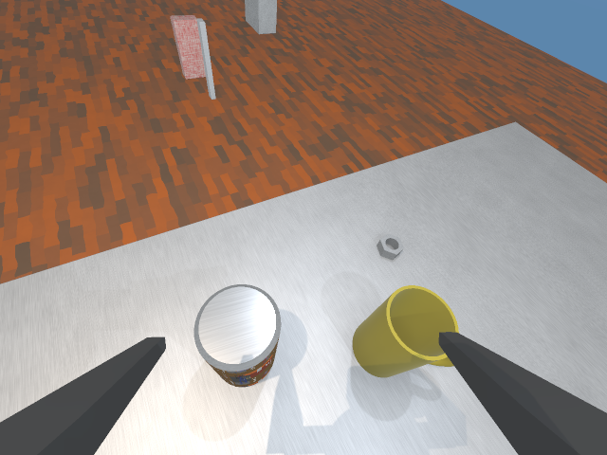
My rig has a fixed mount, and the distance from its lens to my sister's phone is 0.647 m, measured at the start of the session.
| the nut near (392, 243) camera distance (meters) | 0.414 |
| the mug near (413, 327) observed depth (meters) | 0.303 |
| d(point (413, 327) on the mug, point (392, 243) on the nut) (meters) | 0.143 |
